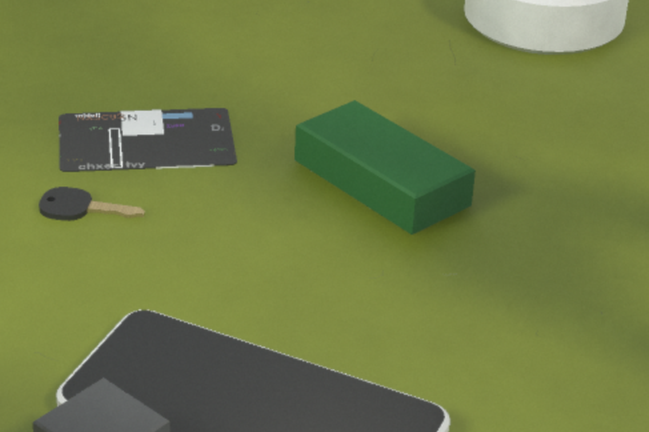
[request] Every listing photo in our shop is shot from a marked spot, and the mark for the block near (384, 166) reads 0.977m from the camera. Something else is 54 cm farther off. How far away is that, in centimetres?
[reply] 151.7
